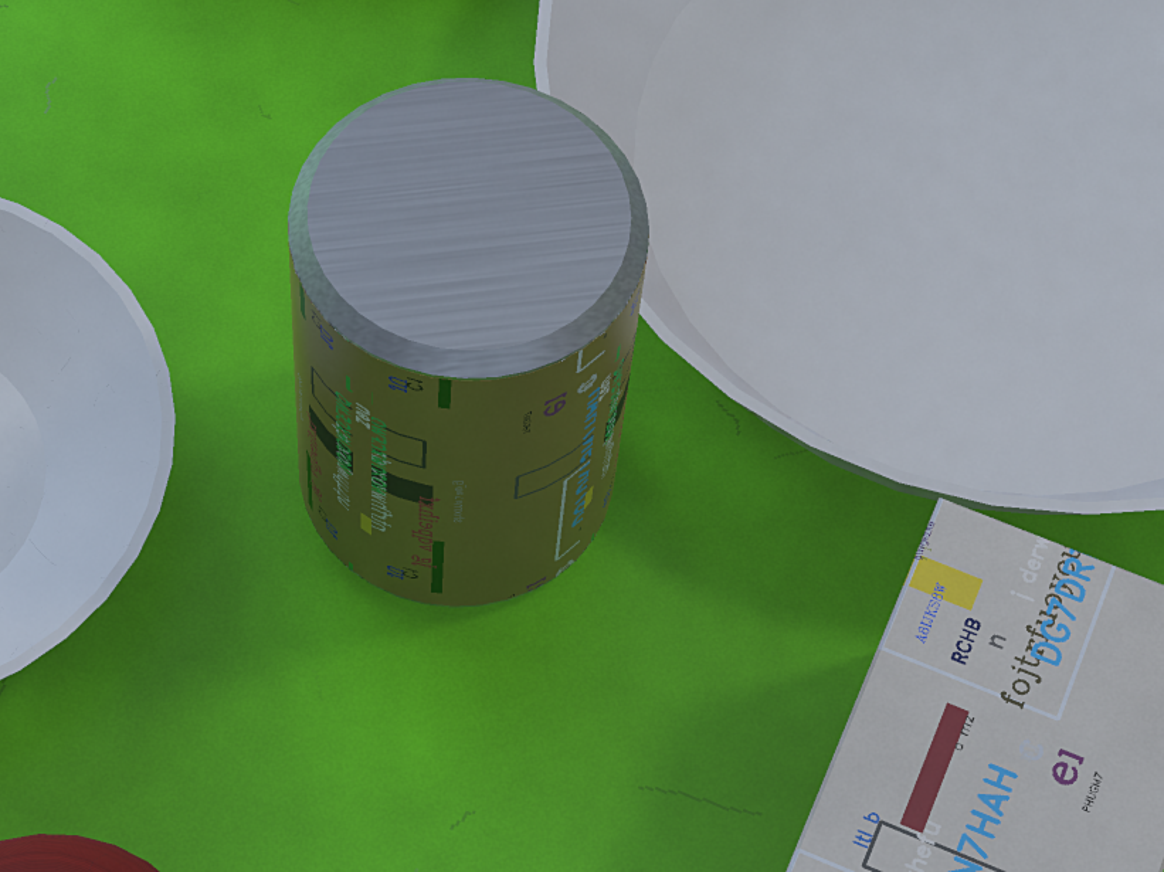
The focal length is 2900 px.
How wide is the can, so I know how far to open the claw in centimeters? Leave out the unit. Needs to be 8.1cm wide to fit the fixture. 7.1
